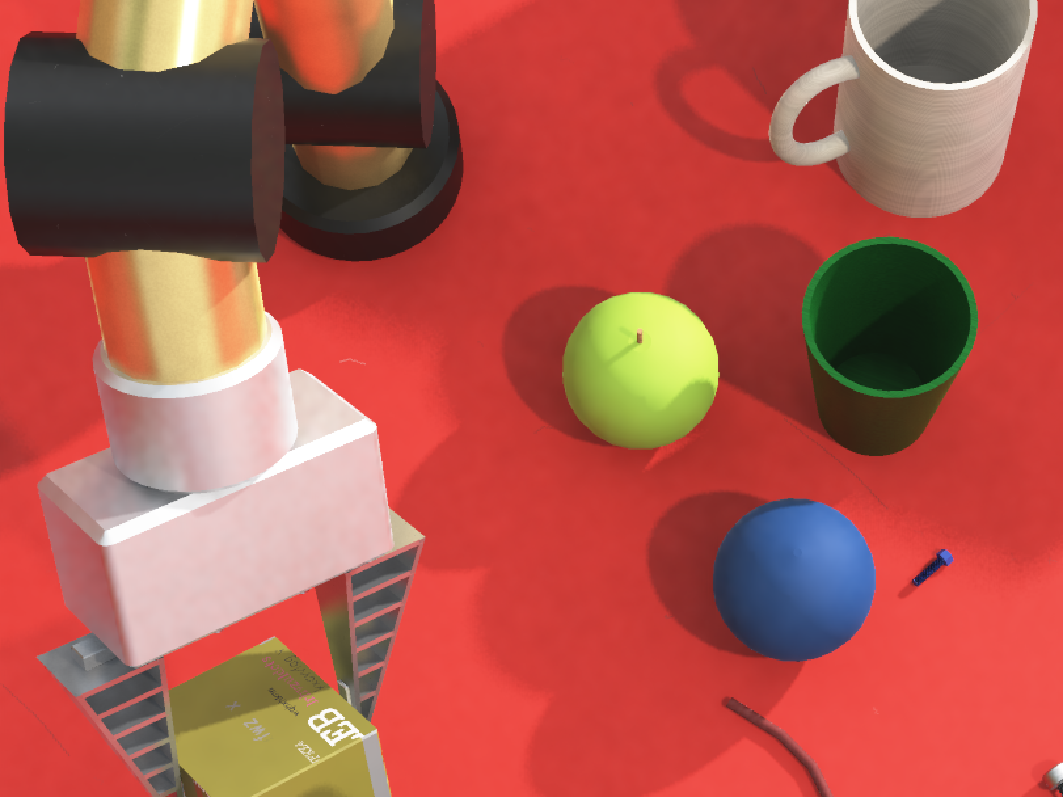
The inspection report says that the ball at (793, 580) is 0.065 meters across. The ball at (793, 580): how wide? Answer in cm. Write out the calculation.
True size ≈ 6.5 cm (given)
There's nothing to calculate: the width is 6.5 cm.
